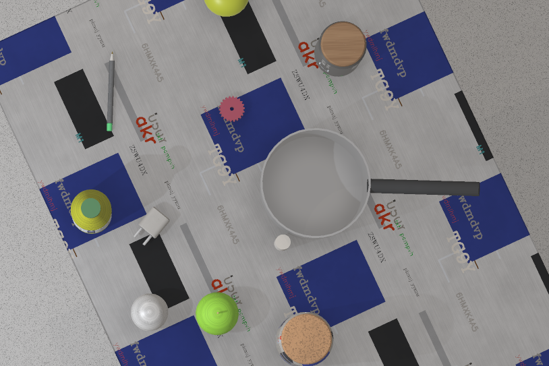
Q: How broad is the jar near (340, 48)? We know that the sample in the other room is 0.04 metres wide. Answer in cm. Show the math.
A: Distance from the camera: about 504.6 cm
Opposite edges: (319, 38), (361, 59)
Size in the image = sqrt((361 - 319)^2 + (59 - 38)^2) = 47 px
Focal length: about 3300 px
Physical size = distance from the camera * size in the image / focal length = 504.6 * 47 / 3300 = 7.2 cm
